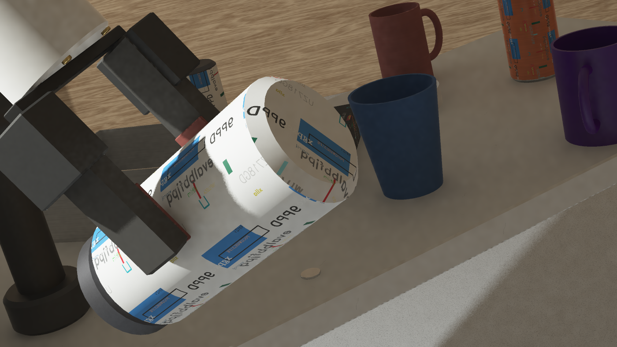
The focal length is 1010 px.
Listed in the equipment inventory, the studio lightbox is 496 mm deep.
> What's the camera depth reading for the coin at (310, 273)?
Approx. 888 mm.
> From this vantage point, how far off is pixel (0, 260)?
Approx. 1110 mm.
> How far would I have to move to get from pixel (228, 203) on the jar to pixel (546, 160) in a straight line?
Approx. 638 mm.
